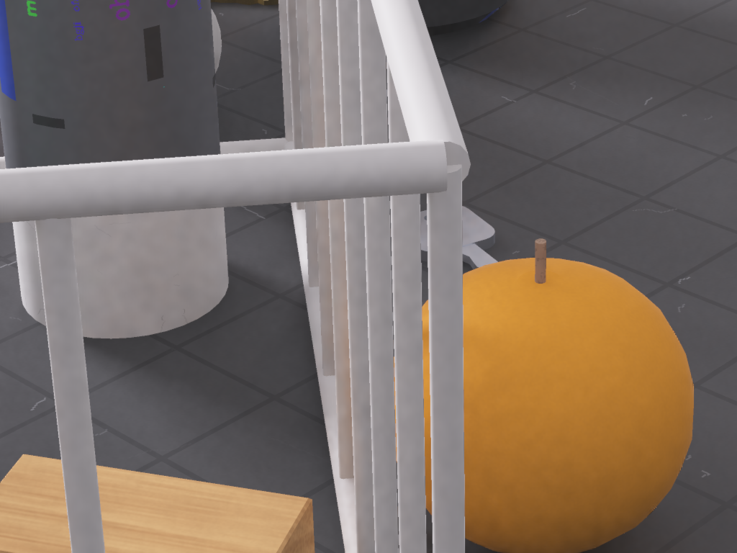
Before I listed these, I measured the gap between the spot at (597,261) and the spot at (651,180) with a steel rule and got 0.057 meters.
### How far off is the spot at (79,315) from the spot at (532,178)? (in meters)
Roughly 0.418 meters

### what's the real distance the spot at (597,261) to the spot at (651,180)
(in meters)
0.057 meters

